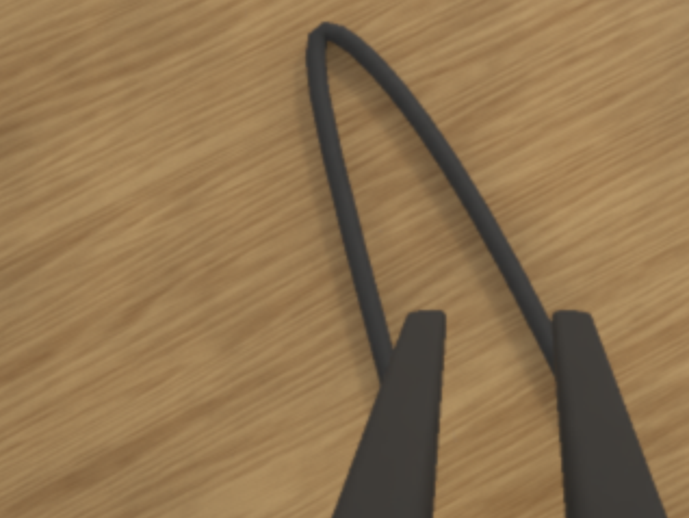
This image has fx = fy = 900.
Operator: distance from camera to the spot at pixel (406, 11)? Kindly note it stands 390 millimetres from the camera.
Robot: The stated value is 390 millimetres.
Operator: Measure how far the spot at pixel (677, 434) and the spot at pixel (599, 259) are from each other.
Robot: I get 74 millimetres.
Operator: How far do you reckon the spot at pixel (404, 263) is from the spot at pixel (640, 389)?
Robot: 106 millimetres
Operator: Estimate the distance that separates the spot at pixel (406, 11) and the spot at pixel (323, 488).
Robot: 202 millimetres
